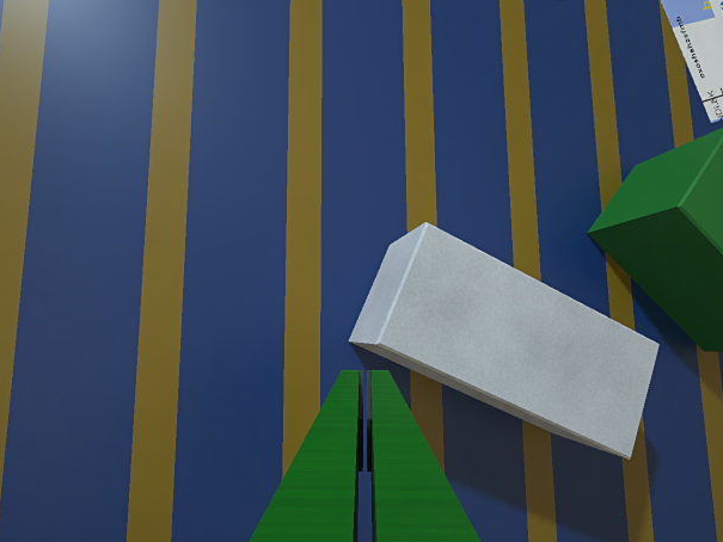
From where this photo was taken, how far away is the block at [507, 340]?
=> About 12.8 cm.
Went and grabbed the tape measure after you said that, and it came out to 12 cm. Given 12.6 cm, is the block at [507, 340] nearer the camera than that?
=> Yes.
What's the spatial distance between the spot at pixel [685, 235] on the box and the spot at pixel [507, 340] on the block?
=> About 8 cm.
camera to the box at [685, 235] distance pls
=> About 14.4 cm.
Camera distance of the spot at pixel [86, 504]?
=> About 11.9 cm.
